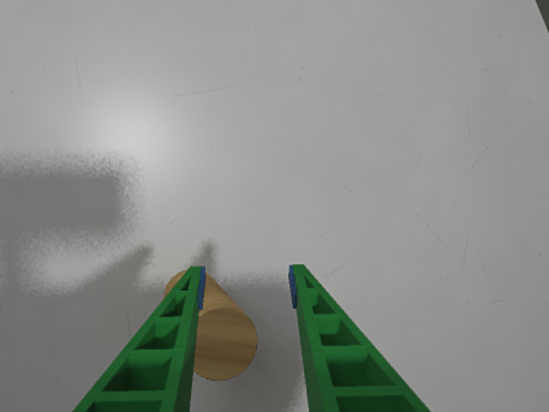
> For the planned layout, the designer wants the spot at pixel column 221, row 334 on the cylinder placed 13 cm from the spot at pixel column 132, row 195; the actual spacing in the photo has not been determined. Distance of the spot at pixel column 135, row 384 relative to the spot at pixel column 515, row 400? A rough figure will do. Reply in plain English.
Roughly 33 cm.
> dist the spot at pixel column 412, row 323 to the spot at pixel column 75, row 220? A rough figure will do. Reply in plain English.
21 cm or so.
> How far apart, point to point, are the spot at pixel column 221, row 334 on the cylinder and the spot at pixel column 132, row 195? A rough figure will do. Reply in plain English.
My estimate is 10 cm.
